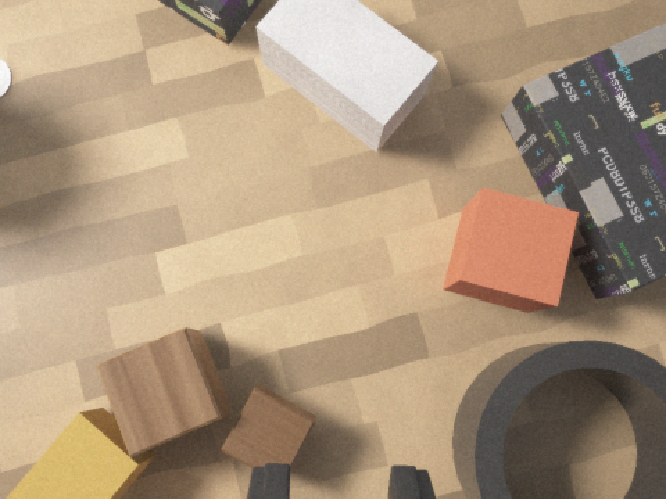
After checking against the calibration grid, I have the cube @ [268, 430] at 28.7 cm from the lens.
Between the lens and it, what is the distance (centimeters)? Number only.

28.7

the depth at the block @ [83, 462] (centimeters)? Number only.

28

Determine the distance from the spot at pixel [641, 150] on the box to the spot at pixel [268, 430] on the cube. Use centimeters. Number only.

19.8

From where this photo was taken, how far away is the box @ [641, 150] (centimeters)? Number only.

30

